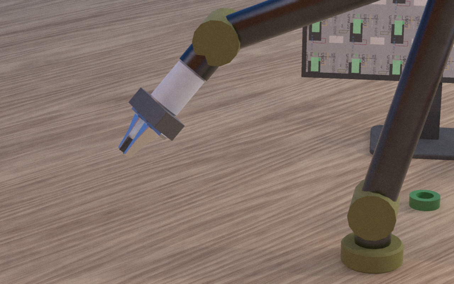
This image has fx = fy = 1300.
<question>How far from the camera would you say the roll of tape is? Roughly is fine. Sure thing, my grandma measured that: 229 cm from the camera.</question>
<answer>229 cm</answer>
